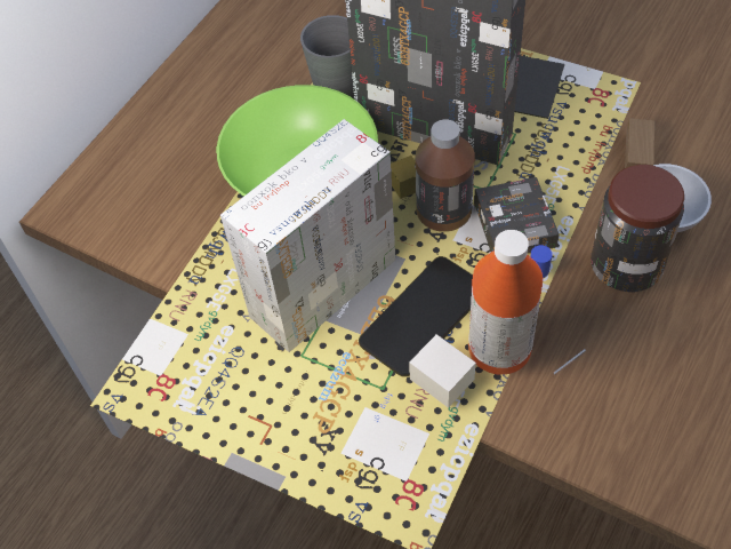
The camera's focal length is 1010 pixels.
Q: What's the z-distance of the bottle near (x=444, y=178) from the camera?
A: approx. 1086 mm
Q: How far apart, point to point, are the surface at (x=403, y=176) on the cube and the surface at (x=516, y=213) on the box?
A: approx. 138 mm
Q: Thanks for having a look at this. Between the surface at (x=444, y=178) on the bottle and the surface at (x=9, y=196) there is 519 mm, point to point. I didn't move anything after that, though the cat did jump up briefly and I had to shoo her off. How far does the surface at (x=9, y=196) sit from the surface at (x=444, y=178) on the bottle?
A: 519 mm
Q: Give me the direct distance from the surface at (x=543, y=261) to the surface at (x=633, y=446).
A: approx. 208 mm
